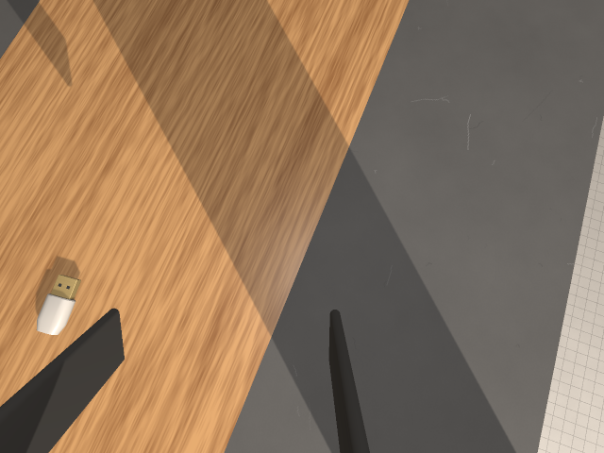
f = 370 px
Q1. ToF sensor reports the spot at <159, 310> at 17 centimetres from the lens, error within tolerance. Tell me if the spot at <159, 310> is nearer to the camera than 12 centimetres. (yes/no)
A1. No.

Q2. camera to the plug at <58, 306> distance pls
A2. 16 centimetres.

